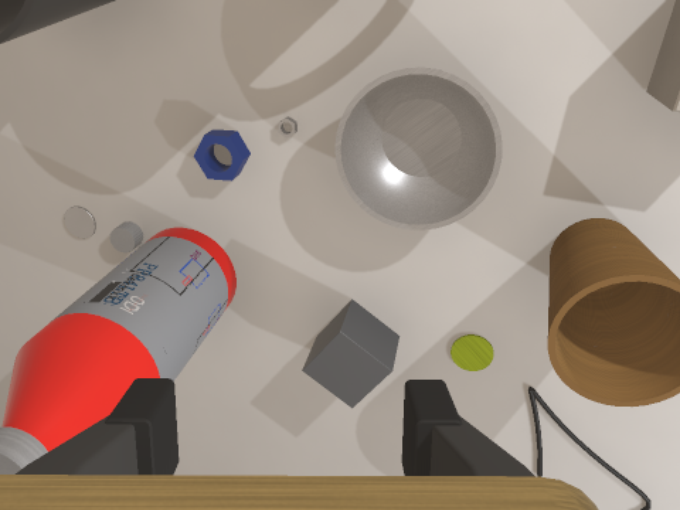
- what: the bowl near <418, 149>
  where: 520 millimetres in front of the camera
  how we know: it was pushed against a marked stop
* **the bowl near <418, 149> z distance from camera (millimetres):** 520
